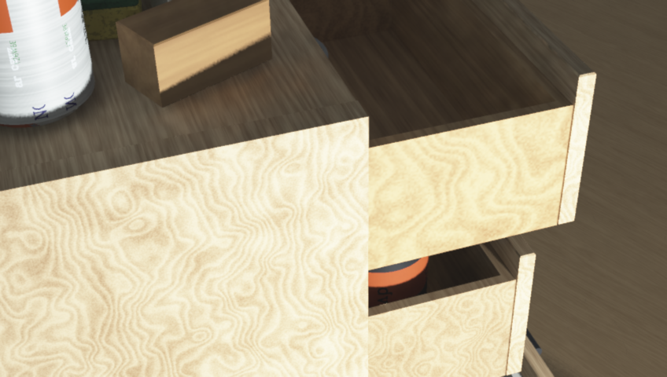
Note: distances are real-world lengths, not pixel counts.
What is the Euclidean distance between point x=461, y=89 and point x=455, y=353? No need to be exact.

around 20 cm

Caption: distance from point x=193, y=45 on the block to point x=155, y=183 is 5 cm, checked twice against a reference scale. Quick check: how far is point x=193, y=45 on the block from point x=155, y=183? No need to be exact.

5 cm

